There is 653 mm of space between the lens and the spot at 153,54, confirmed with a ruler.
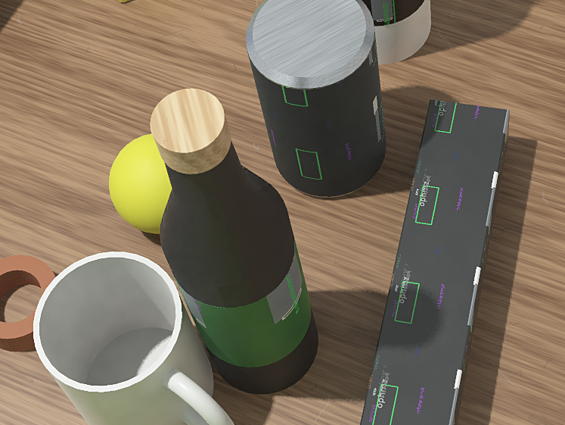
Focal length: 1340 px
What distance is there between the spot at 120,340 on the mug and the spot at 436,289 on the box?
139 mm

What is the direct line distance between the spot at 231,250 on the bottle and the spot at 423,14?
207 mm

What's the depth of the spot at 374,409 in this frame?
523 mm

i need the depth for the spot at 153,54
653 mm

